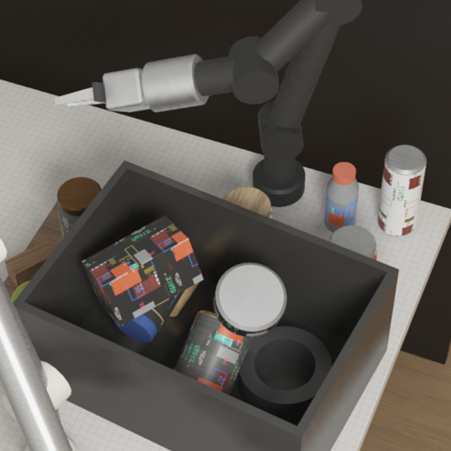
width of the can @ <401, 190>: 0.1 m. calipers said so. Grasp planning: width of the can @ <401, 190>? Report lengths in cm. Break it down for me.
True size ≈ 10.0 cm (given)
There's nothing to calculate: the width is 10.0 cm.
